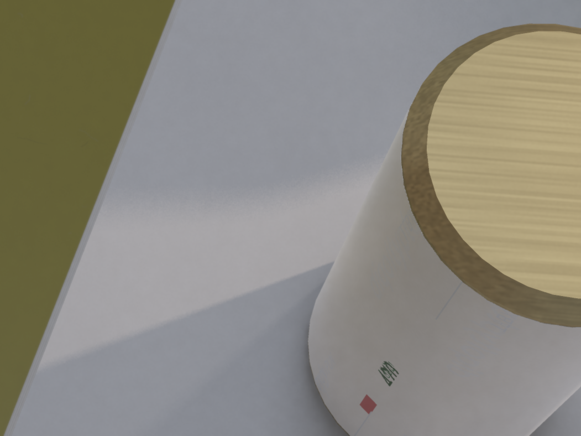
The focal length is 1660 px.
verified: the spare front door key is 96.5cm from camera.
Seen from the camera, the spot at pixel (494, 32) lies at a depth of 33.9cm.
